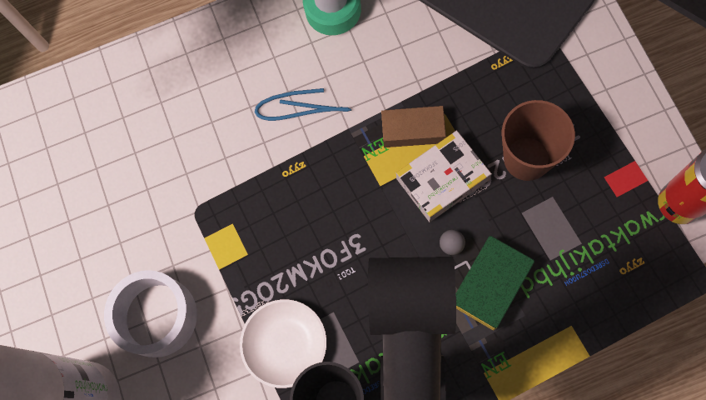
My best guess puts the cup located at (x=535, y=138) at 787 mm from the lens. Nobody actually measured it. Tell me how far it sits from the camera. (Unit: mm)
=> 961 mm
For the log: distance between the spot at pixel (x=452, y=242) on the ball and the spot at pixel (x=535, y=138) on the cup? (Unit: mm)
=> 171 mm
